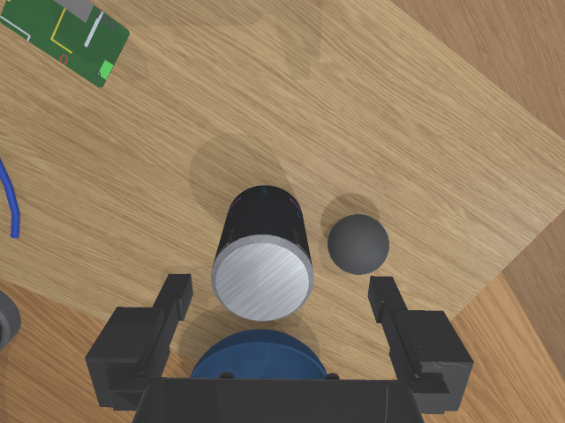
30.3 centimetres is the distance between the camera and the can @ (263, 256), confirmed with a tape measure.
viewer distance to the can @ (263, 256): 30.3 centimetres
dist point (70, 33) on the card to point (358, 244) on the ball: 35.8 centimetres
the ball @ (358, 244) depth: 38.1 centimetres
